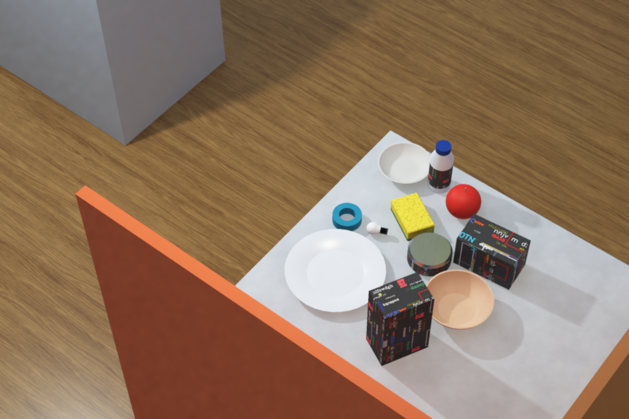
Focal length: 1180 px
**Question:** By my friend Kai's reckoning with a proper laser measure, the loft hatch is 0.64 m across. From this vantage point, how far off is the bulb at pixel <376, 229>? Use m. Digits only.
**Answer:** 2.29

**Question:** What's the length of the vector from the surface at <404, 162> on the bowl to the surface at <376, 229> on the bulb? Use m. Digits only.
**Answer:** 0.19

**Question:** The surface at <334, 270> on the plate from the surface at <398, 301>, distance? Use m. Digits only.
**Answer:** 0.26

